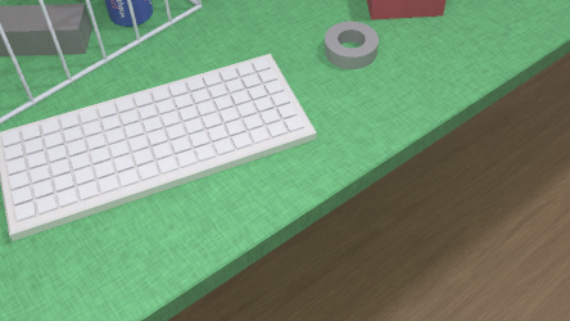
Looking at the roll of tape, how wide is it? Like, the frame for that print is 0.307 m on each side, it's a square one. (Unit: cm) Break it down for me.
Depth ≈ 77.6 cm
Edges: (325, 45), (378, 45)
Size in pixels = 378 − 325 = 53 px
Focal length ≈ 680 px
Real size = depth × size in pixels / focal length = 77.6 × 53 / 680 = 6.0 cm
